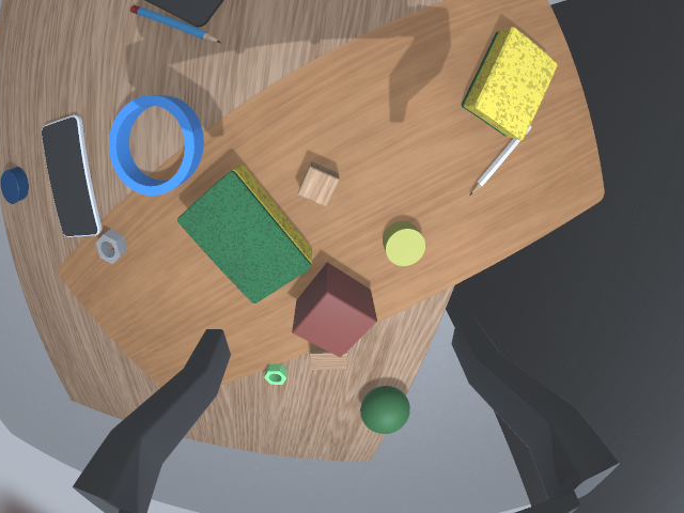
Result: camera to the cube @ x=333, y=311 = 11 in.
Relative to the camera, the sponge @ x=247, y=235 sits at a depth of 10.5 in.
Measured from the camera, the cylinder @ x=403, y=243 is 11.5 in away.
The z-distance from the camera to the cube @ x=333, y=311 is 11 in.
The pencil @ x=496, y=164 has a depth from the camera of 10.8 in.
